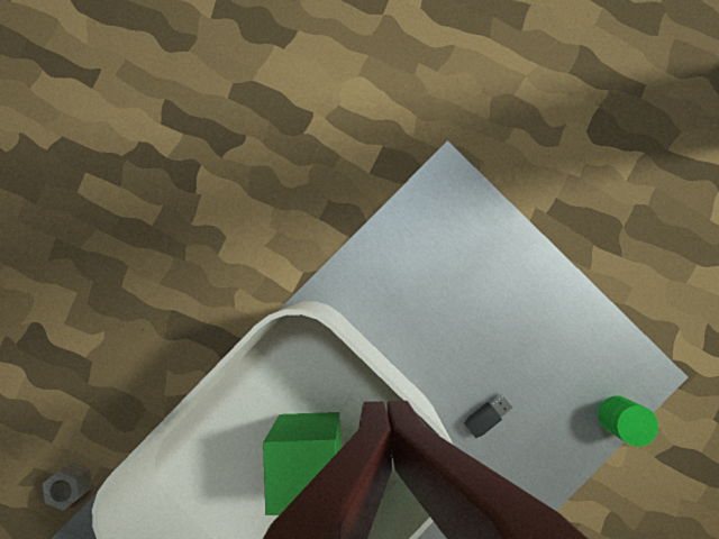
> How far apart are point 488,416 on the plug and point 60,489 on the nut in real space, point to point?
approximately 33.5cm
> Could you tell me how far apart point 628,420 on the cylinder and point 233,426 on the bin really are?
approximately 29.4cm
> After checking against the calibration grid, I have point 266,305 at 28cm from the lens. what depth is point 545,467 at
approximately 27.6cm
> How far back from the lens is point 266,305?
28cm
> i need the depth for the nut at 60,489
approximately 27.3cm
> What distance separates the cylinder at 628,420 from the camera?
approximately 25.5cm
